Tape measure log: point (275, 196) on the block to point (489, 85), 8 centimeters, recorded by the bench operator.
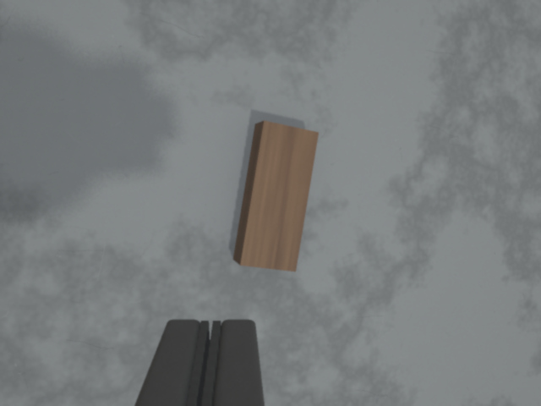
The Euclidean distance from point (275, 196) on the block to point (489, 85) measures 8 centimeters.
